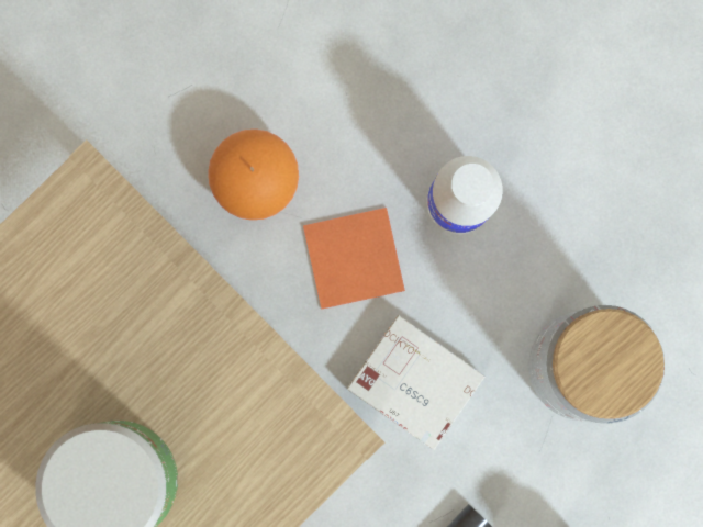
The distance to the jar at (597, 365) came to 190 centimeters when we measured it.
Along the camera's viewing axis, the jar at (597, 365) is 190 centimeters out.
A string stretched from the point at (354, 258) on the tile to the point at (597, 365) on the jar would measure 32 centimeters.
